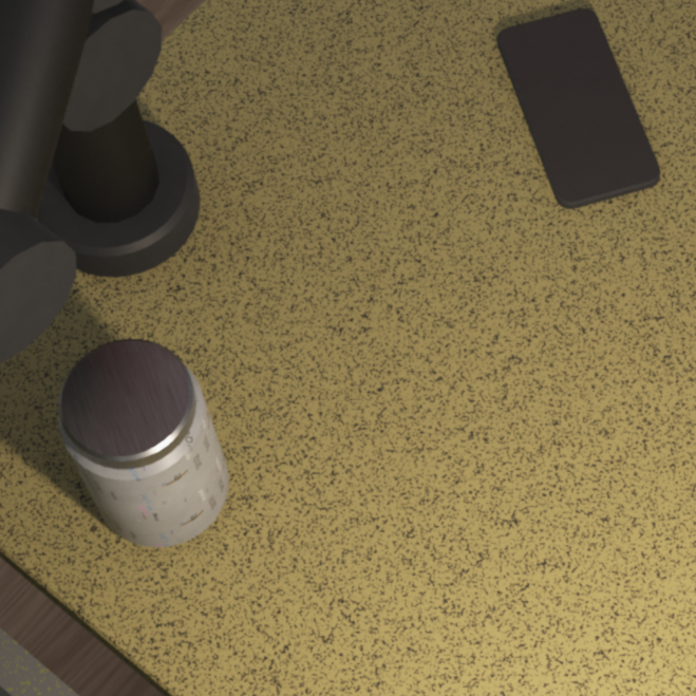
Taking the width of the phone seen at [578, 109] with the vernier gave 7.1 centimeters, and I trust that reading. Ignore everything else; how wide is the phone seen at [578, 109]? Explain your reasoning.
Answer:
Actual size ≈ 7.1 cm (given)
No estimate is needed, so the answer is 7.1 cm.
